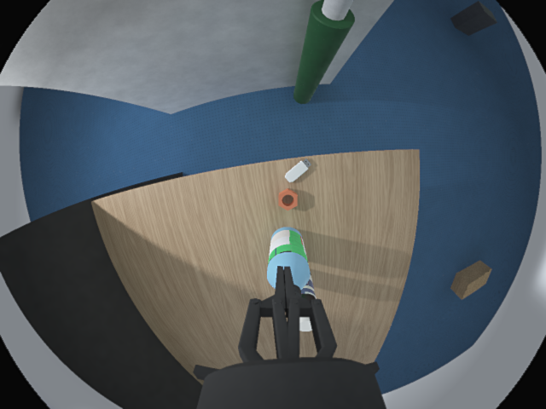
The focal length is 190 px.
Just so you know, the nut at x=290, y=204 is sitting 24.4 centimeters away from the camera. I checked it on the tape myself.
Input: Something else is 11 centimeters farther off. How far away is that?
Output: 35.4 centimeters
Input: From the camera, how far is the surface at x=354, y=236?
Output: roughly 26.2 centimeters
